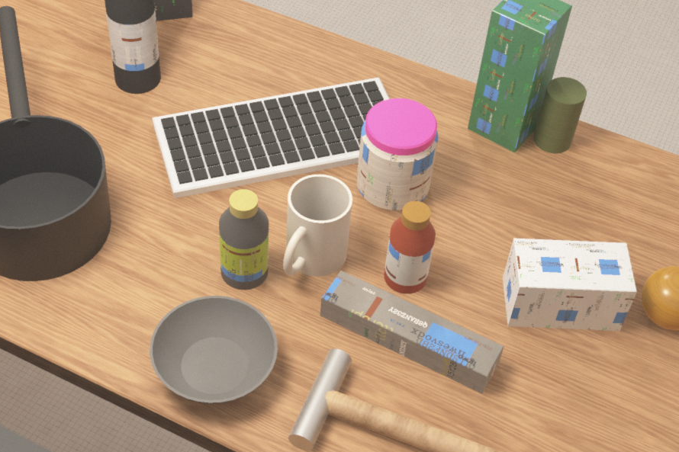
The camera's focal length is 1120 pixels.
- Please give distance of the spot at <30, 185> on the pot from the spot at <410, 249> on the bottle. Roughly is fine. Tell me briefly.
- 47 cm or so.
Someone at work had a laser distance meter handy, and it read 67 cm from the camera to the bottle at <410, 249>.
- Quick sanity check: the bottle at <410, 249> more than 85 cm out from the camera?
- nope
